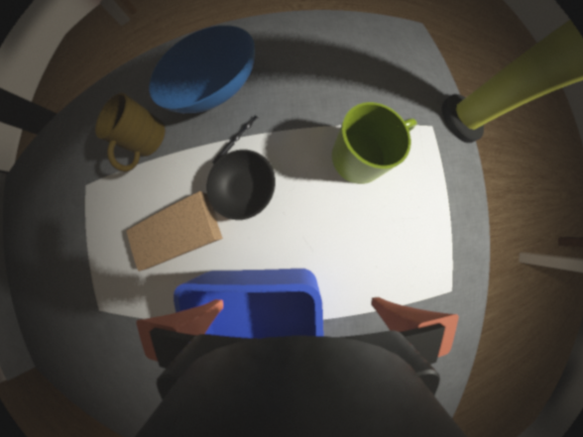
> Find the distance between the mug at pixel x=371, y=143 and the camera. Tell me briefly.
26.6 cm or so.
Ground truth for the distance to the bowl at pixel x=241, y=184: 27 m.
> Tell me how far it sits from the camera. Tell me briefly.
I think there's been a mix-up: it looks like 27.3 cm, not 27 m.
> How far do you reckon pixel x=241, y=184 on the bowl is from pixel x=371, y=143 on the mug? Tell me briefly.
roughly 18.5 cm
